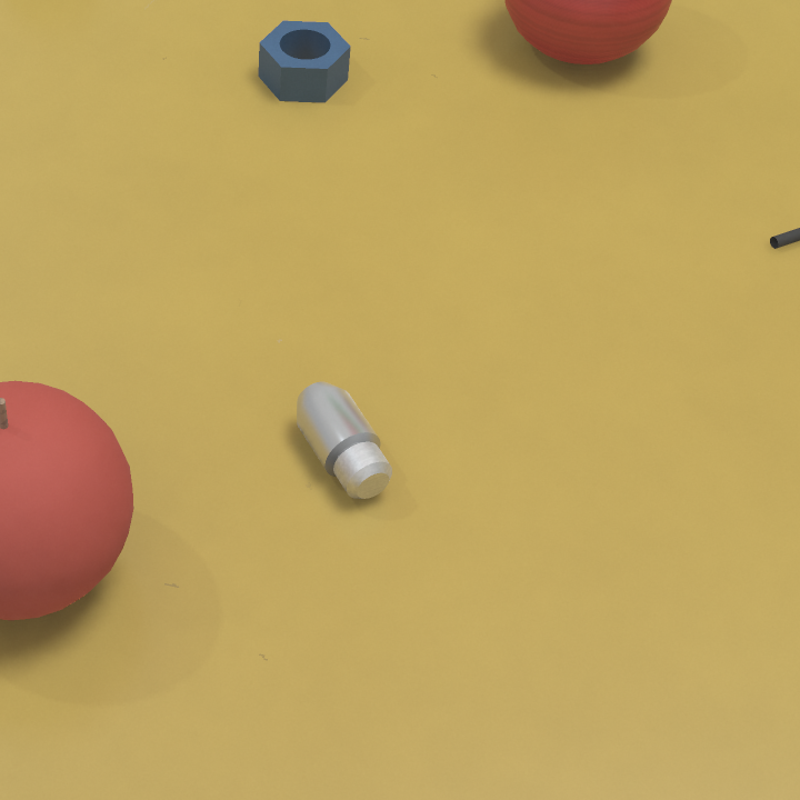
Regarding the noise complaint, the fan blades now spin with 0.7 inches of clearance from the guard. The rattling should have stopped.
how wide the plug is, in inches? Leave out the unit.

0.8

